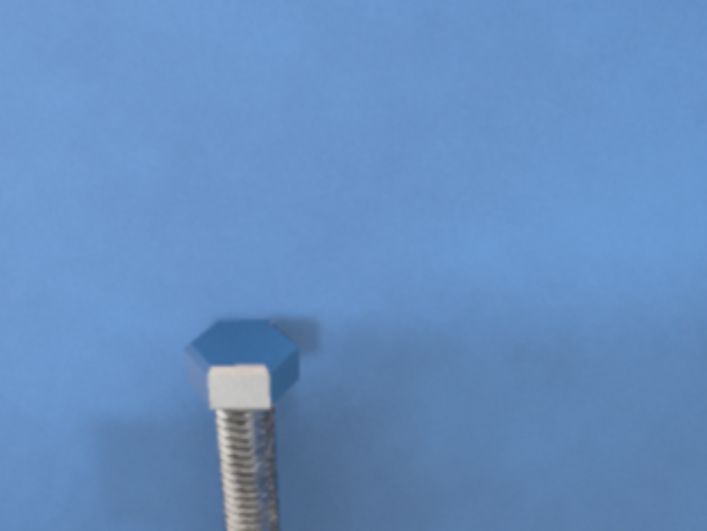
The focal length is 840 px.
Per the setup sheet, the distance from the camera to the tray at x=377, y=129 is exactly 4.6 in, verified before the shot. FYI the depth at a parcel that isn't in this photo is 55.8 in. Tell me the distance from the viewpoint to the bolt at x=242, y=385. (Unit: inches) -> 4.6 in
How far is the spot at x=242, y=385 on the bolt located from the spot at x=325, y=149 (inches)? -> 1.4 in
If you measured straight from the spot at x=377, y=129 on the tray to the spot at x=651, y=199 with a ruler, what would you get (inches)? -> 1.6 in
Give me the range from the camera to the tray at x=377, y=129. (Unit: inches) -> 4.6 in
